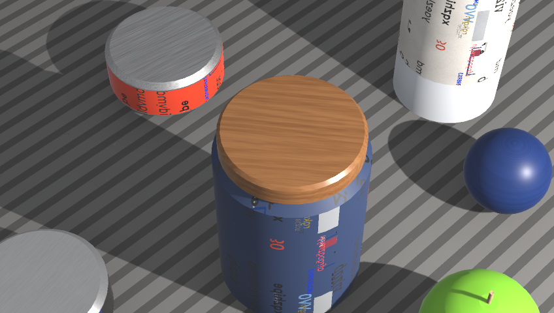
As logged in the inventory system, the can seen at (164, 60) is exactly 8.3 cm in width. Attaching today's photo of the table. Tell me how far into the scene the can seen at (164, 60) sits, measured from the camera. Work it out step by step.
Actual span ≈ 8.3 cm (given)
Opposite edges: (107, 68), (223, 53)
Span in pixels = sqrt((223 - 107)^2 + (68 - 53)^2) = 117 px
Focal length ≈ 980 px
Distance = focal length * actual span / span in pixels = 980 * 8.3 / 117 = 69.5 cm
